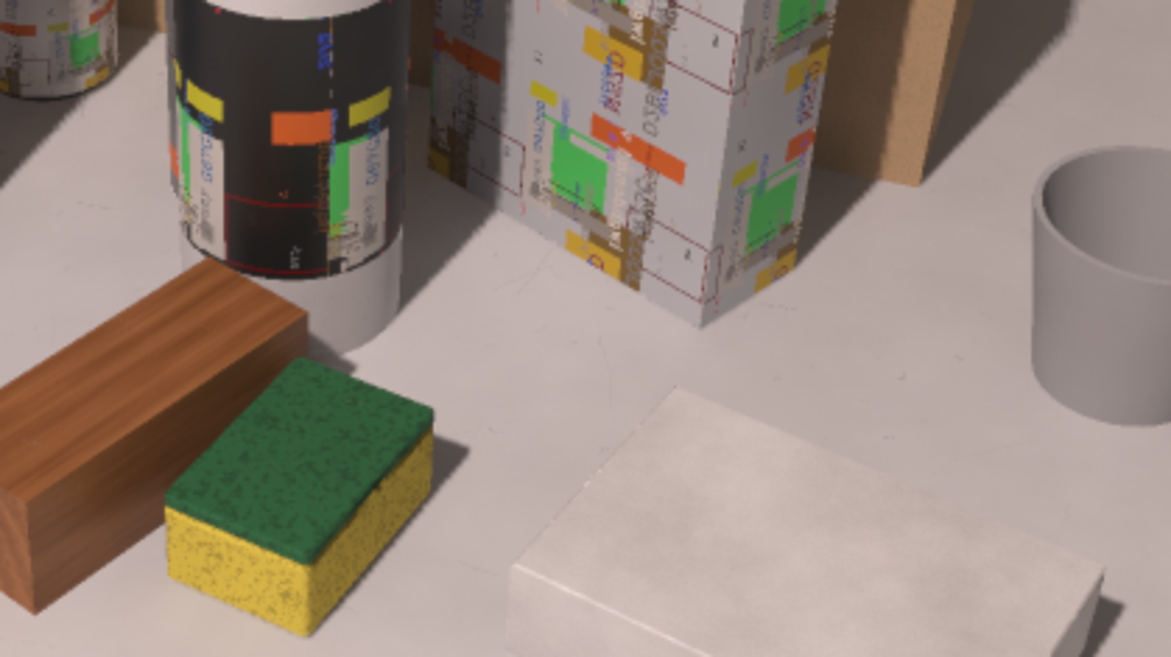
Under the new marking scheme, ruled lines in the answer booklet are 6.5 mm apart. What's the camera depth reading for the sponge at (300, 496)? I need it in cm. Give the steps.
Actual size ≈ 6.8 cm
Edge pixels: (226, 429), (376, 555)
Size in pixels = √((376 - 226)² + (555 - 429)²) = 196 px
Focal length ≈ 2390 px
Depth = focal length · actual size / size in pixels = 2390 · 6.8 / 196 = 82.9 cm
